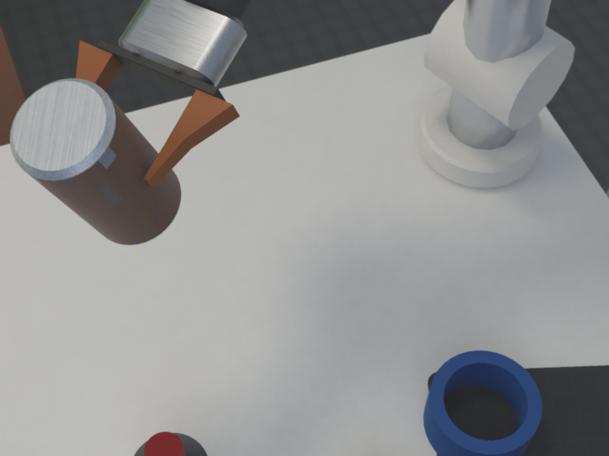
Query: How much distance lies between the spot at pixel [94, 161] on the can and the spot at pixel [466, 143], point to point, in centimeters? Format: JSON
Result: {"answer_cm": 58.2}
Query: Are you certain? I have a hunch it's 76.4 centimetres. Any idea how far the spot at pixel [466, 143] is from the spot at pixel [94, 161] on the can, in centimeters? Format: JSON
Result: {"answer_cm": 58.2}
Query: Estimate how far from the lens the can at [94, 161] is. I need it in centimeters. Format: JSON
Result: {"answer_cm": 55.3}
